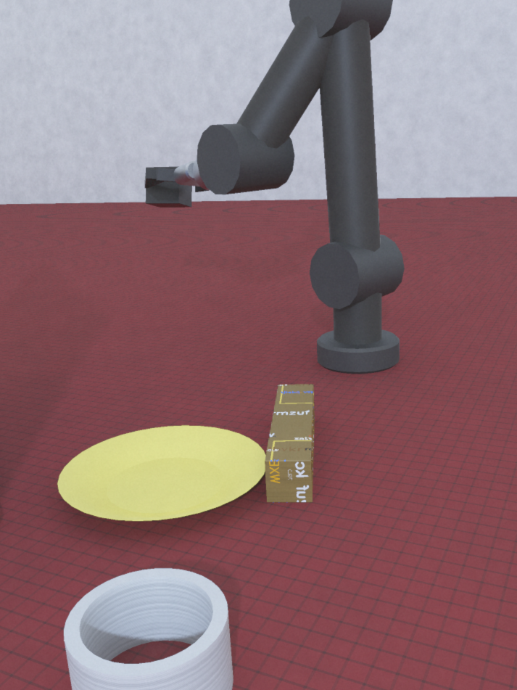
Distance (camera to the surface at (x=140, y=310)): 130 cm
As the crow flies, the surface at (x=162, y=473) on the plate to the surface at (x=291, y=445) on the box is 13 cm.
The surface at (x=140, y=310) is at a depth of 130 cm.
